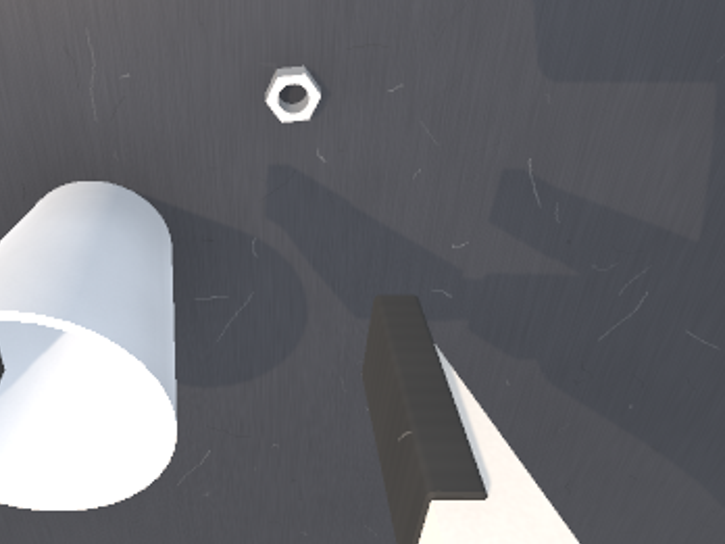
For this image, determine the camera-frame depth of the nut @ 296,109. 21.3cm.
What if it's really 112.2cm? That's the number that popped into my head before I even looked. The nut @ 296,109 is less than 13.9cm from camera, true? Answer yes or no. No.
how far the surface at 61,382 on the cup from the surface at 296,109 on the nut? 13cm.
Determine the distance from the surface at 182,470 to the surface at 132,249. 17.2cm.
